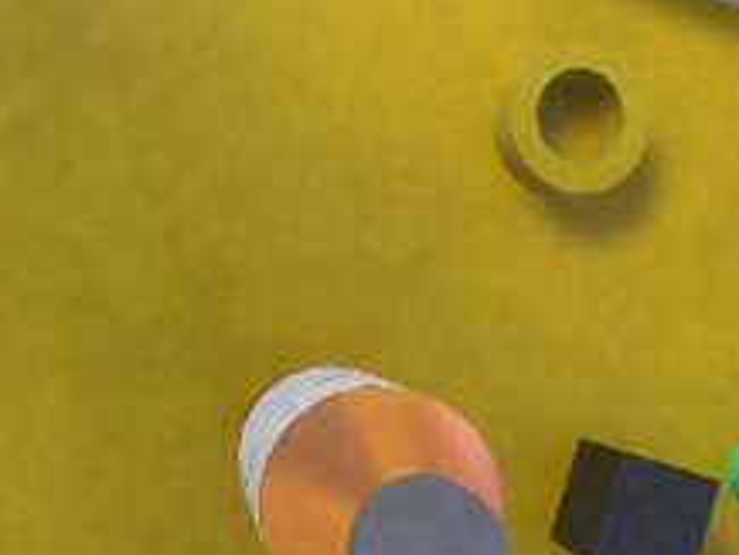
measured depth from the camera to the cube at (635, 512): 0.31 metres.
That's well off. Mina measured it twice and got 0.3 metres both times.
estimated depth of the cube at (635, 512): 0.3 metres.
